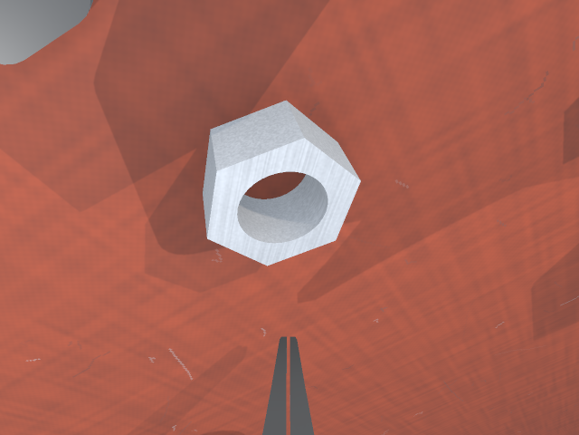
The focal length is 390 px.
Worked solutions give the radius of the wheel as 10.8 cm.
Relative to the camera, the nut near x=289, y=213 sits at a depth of 10.2 cm.
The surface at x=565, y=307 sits 19.8 cm from the camera.
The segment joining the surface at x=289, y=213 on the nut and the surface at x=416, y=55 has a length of 4.8 cm.
